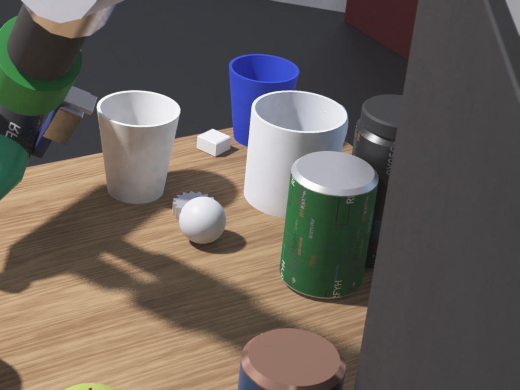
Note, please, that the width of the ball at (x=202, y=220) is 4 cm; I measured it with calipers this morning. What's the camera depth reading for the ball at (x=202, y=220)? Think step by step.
Physical size ≈ 4.0 cm (your figure)
Edge pixels: (179, 220), (225, 220)
Size in the image = 225 − 179 = 46 px
Focal length ≈ 1140 px
Depth = focal length × physical size / size in the image = 1140 × 4.0 / 46 = 99.1 cm
